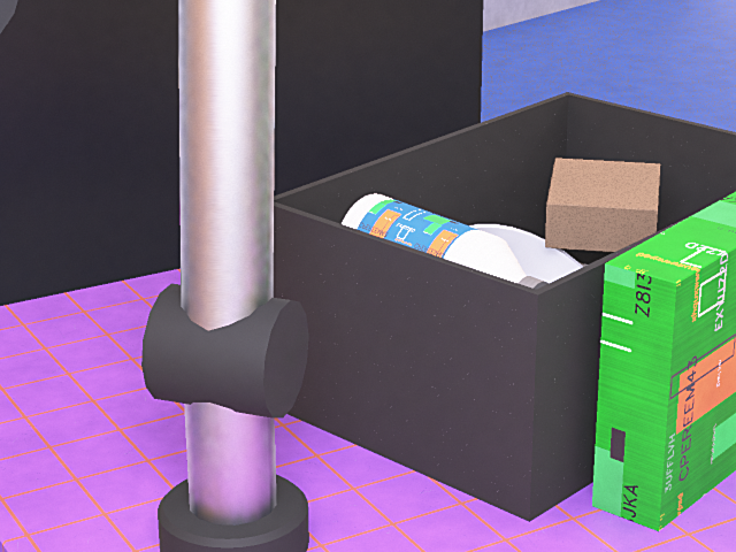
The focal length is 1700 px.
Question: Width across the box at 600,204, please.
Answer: 0.08 m

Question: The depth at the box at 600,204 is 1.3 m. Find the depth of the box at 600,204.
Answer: 1.3 m

